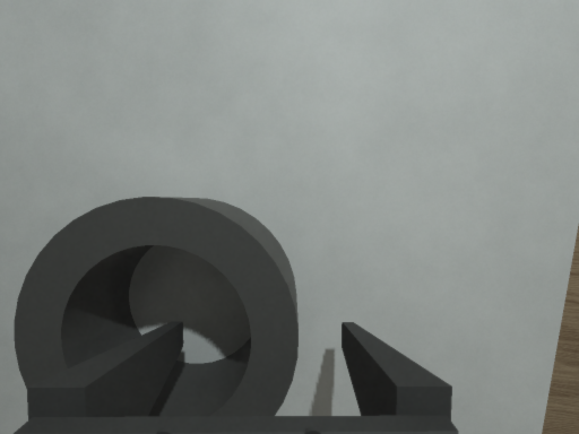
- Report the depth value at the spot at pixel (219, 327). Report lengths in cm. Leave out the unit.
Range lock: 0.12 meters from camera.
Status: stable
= 12
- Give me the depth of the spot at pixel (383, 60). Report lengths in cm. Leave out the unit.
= 11.3
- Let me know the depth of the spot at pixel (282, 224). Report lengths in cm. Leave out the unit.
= 11.7
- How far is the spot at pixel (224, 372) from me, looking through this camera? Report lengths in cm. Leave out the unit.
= 10.8
